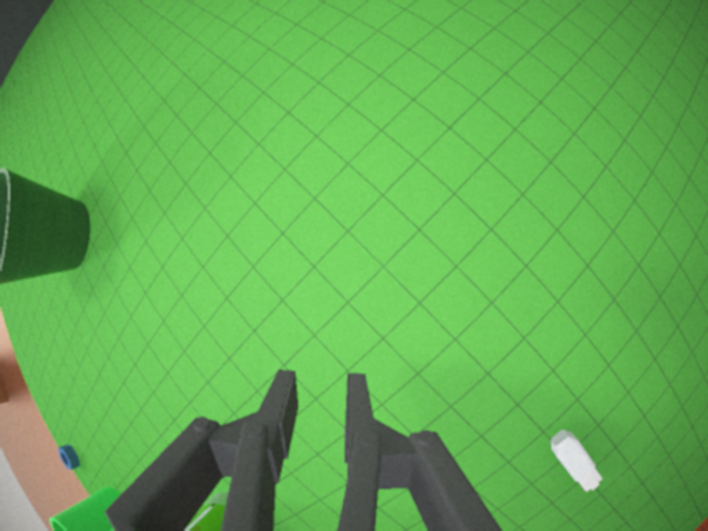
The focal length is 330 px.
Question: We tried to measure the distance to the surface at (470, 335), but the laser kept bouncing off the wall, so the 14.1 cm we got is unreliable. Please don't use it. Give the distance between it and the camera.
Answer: 15.2 cm

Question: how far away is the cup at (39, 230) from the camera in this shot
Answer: 15.6 cm

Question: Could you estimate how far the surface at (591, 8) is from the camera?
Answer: 13.4 cm

